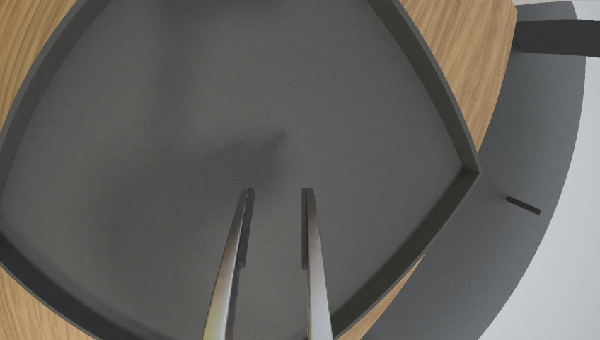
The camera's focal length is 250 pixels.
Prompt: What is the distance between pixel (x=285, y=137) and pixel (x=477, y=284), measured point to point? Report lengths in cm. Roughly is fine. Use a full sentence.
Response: The straight-line distance between pixel (x=285, y=137) and pixel (x=477, y=284) is 256 centimeters.

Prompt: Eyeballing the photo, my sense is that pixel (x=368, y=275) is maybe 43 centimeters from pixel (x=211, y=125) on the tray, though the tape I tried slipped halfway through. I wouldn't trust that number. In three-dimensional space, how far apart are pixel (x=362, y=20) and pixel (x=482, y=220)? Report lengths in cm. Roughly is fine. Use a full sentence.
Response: The Euclidean distance from pixel (x=362, y=20) to pixel (x=482, y=220) measures 186 centimeters.

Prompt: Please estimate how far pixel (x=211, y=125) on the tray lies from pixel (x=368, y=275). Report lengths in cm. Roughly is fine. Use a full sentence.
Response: Going straight from pixel (x=211, y=125) on the tray to pixel (x=368, y=275) covers 18 centimeters.

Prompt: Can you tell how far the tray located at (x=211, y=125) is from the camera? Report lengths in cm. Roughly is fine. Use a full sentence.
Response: The depth of the tray located at (x=211, y=125) is 13 centimeters.

